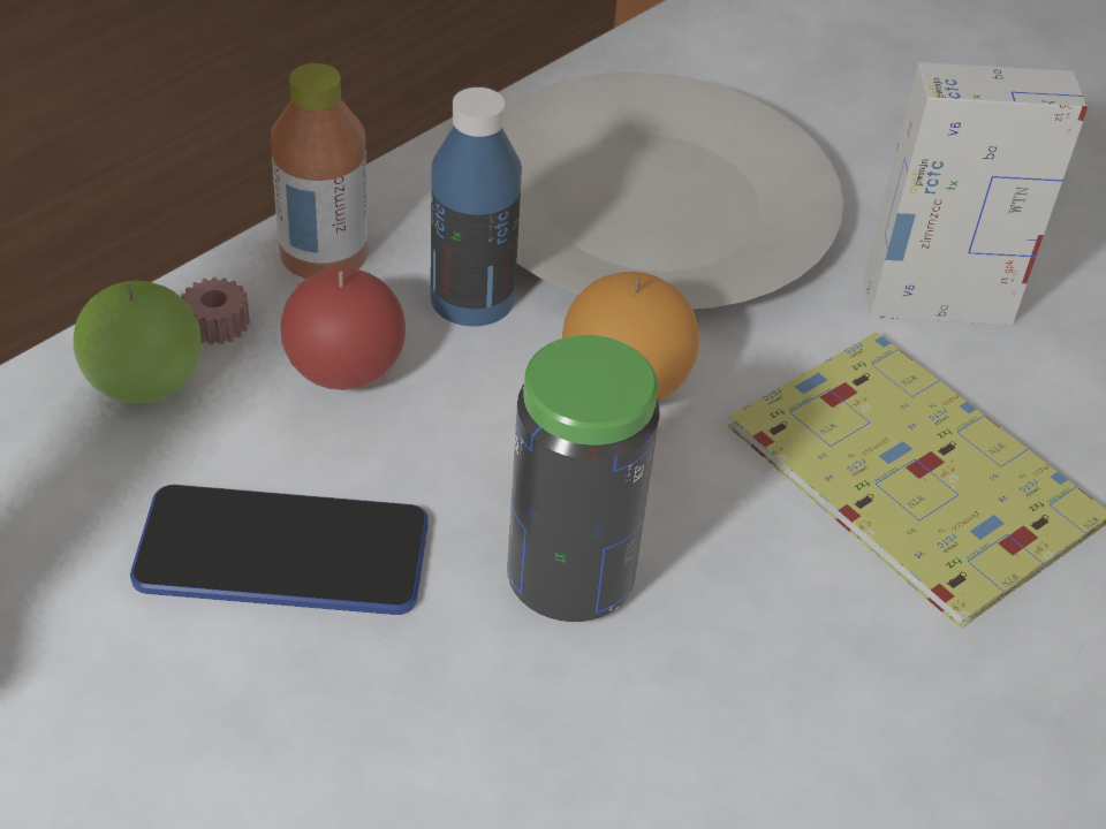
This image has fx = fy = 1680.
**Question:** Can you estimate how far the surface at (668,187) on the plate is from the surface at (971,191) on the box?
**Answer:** ~23 cm.

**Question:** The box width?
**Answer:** ~9.9 cm.

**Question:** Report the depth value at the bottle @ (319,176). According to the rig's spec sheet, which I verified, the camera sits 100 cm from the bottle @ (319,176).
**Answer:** 100 cm.

